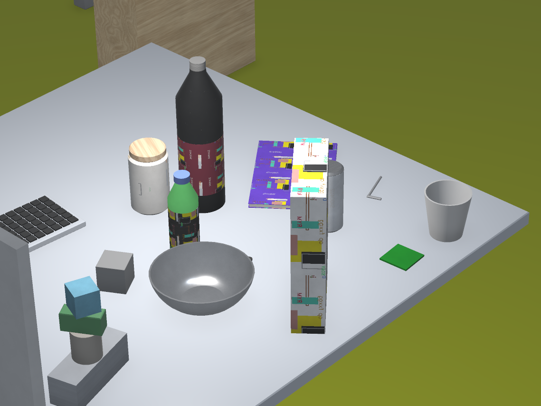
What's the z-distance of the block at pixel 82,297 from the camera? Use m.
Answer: 2.7 meters
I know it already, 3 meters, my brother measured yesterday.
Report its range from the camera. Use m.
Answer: 3 meters
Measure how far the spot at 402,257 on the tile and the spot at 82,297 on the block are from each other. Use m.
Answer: 0.8 meters
